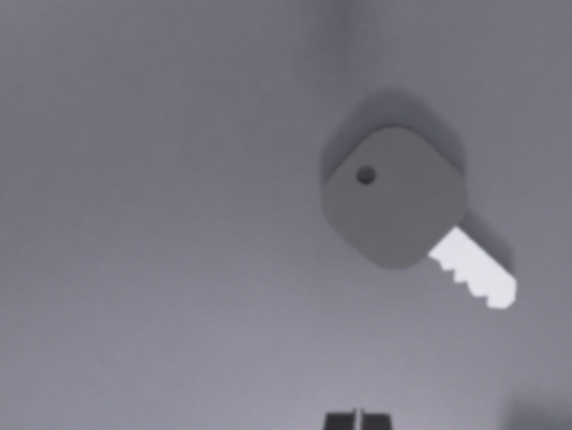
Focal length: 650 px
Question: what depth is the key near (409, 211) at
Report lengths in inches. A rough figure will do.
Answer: 5 inches.

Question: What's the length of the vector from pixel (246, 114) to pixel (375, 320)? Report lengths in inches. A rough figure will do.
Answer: 2 inches.

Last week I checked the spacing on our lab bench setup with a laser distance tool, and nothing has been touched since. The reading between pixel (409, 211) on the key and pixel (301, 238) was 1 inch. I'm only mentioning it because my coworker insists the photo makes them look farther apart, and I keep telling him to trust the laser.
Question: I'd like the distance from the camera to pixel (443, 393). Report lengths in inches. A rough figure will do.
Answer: 6 inches.

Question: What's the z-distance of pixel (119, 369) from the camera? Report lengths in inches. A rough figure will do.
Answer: 6 inches.

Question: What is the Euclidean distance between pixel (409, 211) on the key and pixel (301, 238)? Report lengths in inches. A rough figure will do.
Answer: 1 inch.

